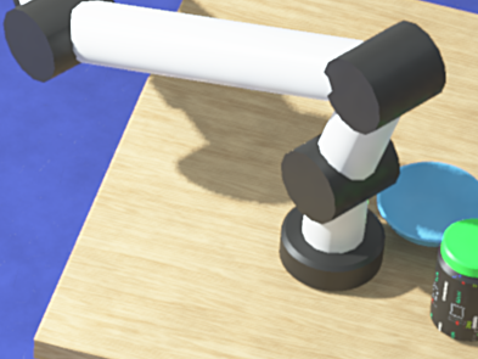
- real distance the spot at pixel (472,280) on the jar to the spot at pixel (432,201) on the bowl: 0.2 m
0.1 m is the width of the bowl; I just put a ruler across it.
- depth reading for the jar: 3.9 m
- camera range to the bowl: 4.1 m
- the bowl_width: 0.1 m
